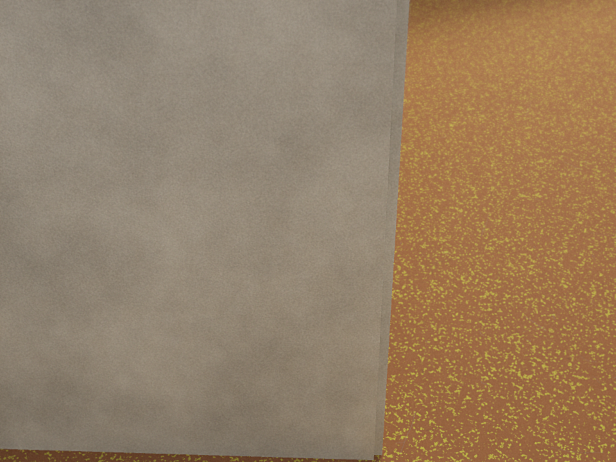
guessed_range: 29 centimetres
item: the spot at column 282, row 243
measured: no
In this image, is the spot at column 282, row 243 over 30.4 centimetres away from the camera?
No.
